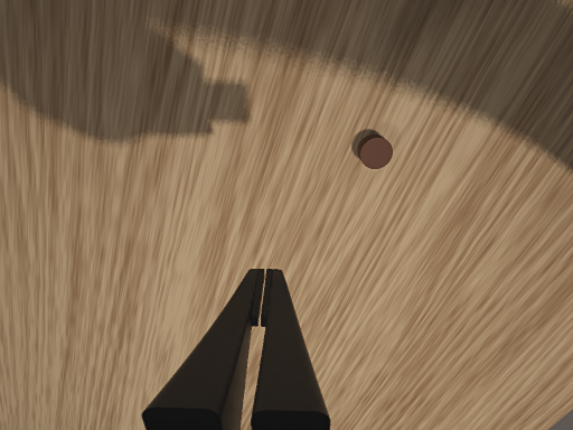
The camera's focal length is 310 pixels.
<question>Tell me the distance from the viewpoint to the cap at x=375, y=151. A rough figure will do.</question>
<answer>20 centimetres</answer>
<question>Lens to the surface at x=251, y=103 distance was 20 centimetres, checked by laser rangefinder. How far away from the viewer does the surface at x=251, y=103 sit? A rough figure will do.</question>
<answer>20 centimetres</answer>
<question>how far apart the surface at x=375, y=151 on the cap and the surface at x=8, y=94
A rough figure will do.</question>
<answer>24 centimetres</answer>
